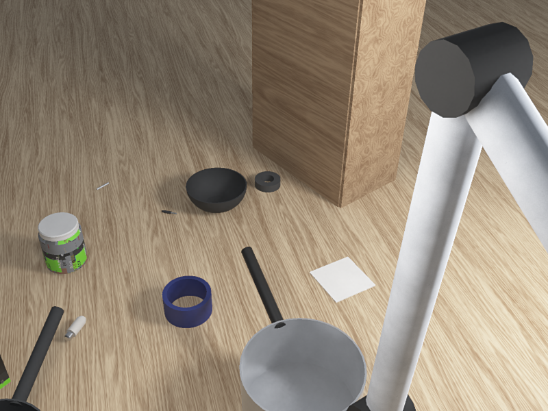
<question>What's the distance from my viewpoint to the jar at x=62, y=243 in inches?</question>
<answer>49</answer>
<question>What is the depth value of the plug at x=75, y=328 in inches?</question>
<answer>46</answer>
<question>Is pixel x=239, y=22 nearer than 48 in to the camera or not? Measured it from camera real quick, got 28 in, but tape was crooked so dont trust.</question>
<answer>No</answer>
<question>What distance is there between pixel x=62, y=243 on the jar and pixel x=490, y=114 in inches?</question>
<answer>38</answer>
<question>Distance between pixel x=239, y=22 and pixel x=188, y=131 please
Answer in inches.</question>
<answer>32</answer>
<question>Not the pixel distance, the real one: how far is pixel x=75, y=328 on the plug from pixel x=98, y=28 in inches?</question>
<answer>58</answer>
